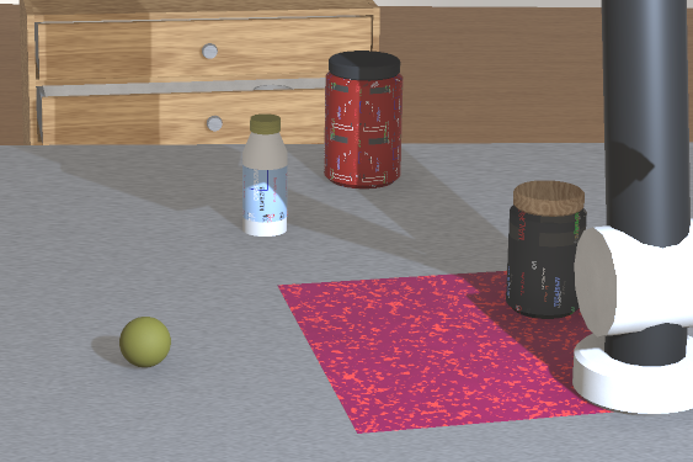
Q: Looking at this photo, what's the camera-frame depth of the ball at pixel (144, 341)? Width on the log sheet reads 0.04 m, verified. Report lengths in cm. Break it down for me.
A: True size: about 4.0 cm, as given
Edge pixels: (120, 341), (170, 341)
Size in the image = 170 - 120 = 50 px
Focal length: about 2100 px
Distance from the camera = focal length * true size / size in the image = 2100 * 4.0 / 50 = 168.0 cm
